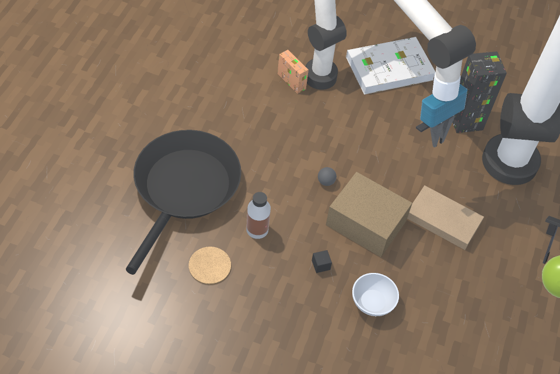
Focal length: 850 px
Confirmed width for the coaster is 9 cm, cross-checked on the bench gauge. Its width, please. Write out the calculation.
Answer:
True size: about 9.0 cm (your figure)
Answer: 9.0 cm
